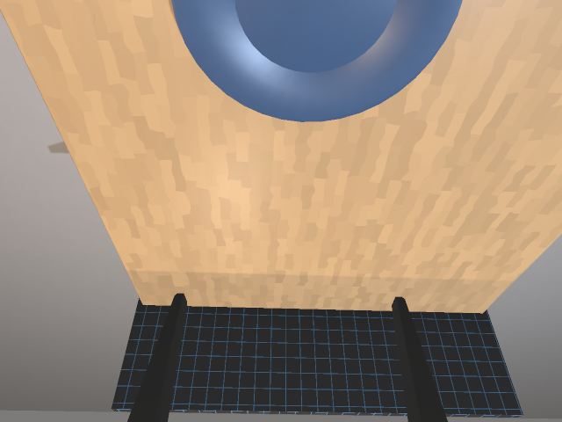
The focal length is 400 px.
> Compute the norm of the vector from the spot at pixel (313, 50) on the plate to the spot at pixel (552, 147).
322 millimetres
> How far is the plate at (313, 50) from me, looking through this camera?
387 millimetres
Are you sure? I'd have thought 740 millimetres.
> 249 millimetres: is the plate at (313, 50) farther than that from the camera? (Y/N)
Y
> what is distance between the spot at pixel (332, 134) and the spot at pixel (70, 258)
1810 millimetres
